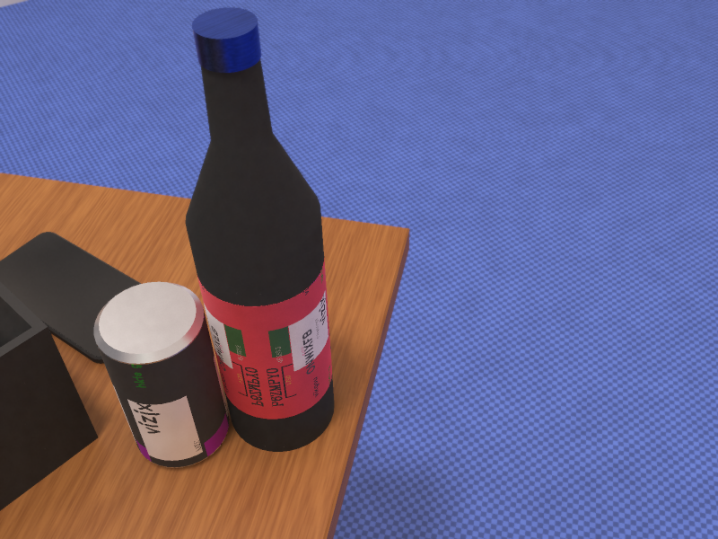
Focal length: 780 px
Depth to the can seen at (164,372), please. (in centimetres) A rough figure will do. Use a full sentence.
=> Measured from the camera, the can seen at (164,372) is 46 centimeters away.
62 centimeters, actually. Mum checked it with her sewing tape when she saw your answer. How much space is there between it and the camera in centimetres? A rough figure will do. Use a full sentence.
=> Relative to the camera, the can seen at (164,372) sits at a depth of 62 centimeters.
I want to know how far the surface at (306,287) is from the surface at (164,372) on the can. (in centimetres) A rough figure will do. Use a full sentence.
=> The surface at (164,372) on the can and the surface at (306,287) are 13 centimeters apart.
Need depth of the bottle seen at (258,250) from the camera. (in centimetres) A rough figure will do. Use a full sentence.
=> The bottle seen at (258,250) sits 55 centimeters from the camera.
